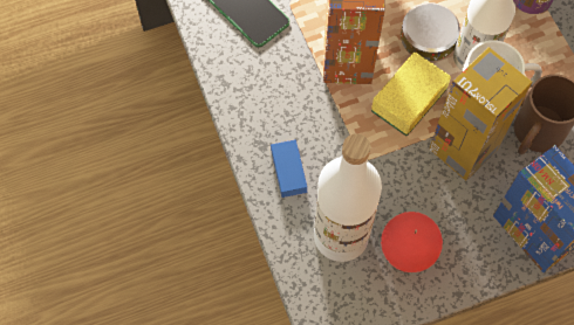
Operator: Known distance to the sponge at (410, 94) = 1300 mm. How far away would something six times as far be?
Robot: 7800 mm
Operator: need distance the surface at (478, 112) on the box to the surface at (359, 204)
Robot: 191 mm
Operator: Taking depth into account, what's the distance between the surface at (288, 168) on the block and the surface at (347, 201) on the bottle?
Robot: 222 mm
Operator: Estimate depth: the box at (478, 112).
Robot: 1130 mm
